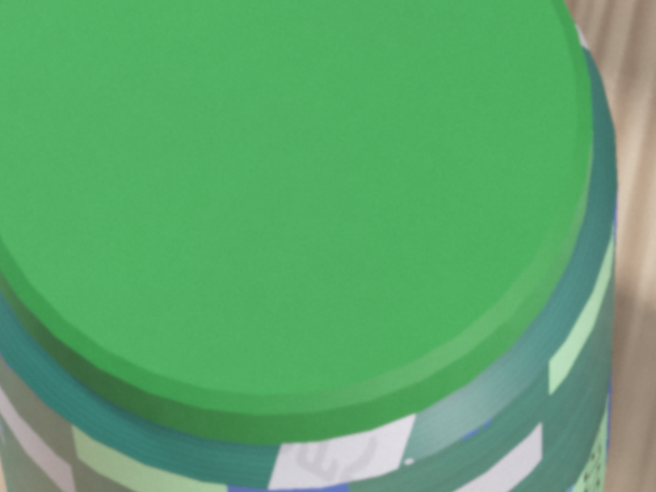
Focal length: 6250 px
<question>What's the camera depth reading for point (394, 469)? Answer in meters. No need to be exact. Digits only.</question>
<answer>0.81</answer>
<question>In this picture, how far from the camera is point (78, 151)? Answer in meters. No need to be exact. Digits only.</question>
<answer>0.8</answer>
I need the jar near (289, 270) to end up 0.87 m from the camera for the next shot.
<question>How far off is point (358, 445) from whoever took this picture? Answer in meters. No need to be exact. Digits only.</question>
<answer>0.81</answer>
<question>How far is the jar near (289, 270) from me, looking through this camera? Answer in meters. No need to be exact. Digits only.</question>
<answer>0.8</answer>
